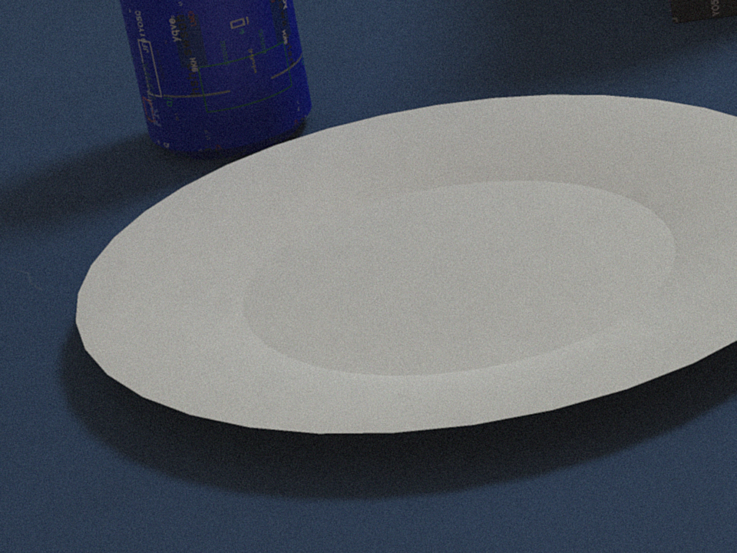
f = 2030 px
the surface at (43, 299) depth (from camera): 64.8 cm
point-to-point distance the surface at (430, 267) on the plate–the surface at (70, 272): 12.6 cm
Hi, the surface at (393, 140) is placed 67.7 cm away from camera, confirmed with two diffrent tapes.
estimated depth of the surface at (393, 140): 67.7 cm
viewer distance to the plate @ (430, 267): 60.1 cm
